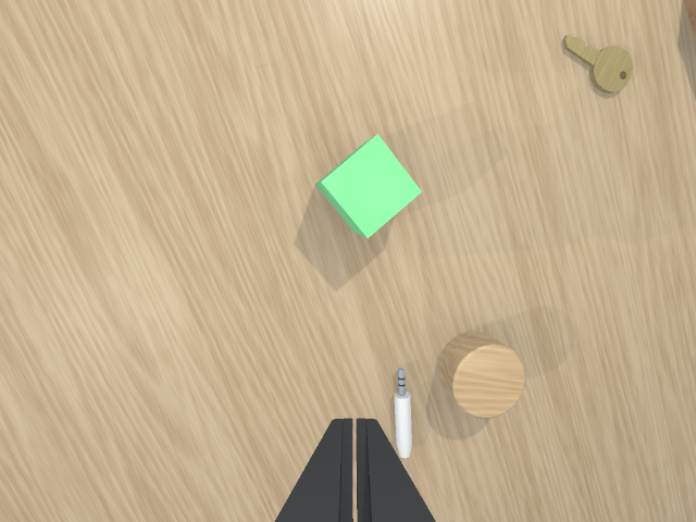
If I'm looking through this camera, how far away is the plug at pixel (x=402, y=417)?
about 8.2 inches
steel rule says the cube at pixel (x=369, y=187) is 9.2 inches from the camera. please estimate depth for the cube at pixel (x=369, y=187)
9.2 inches
